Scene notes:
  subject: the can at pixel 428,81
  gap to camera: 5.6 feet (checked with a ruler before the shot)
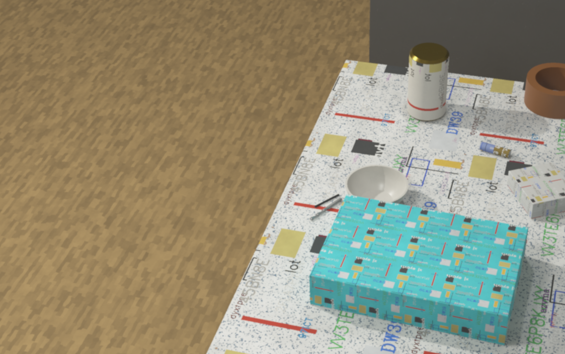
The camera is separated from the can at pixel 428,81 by 5.6 feet.
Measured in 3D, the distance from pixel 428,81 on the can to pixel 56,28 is 8.4 feet.
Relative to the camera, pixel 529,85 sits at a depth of 5.8 feet.
